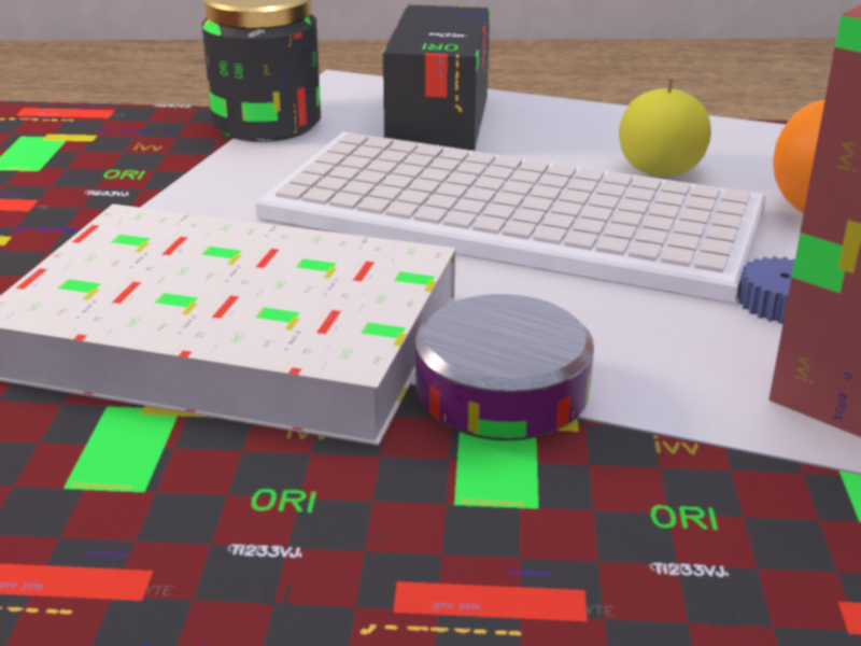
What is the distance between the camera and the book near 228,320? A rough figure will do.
56 cm

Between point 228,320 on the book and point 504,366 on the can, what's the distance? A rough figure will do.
14 cm

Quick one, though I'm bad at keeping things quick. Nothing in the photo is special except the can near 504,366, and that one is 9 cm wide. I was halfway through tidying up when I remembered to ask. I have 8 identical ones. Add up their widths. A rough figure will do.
72 cm

